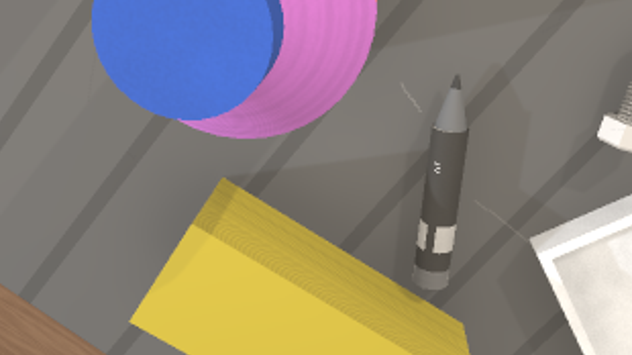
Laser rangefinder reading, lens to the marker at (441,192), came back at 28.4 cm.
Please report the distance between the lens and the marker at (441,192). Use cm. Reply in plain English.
The answer is 28.4cm.

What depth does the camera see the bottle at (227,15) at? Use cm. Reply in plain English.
The depth is 11.7cm.

